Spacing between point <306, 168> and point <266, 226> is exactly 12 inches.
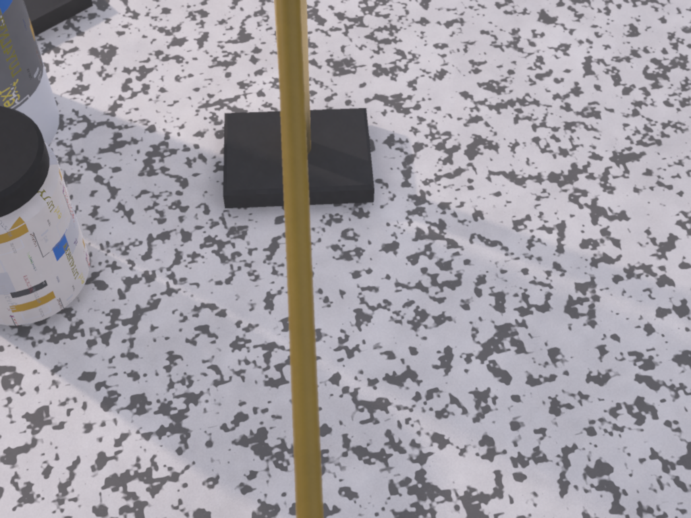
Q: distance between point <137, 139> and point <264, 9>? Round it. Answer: Approx. 5 inches.
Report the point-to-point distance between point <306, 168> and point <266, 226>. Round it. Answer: 12 inches.
